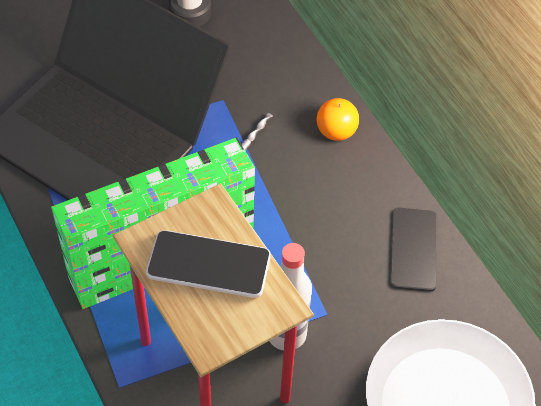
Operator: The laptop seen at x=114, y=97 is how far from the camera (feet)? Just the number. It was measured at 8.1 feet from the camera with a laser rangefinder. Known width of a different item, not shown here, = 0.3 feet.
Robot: 8.1
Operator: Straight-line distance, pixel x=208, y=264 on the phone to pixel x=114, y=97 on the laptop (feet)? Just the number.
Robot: 2.5
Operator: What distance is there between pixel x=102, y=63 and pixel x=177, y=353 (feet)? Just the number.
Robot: 2.3
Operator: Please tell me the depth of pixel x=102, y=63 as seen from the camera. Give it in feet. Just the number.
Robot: 8.1
